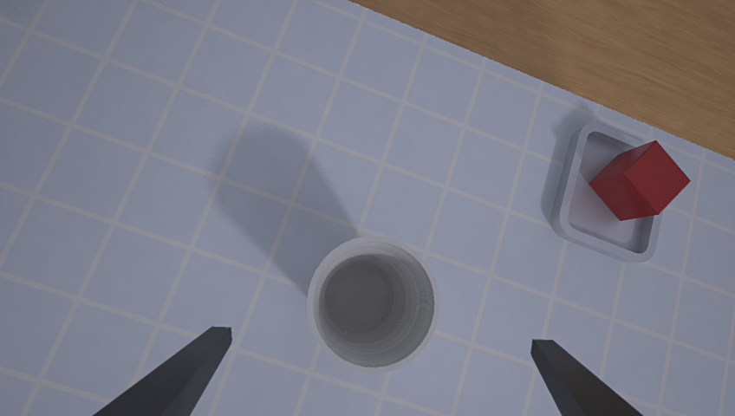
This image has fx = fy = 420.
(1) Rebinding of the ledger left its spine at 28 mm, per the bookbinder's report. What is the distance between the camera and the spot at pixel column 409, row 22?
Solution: 1072 mm
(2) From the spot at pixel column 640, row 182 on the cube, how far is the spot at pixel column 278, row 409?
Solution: 300 mm
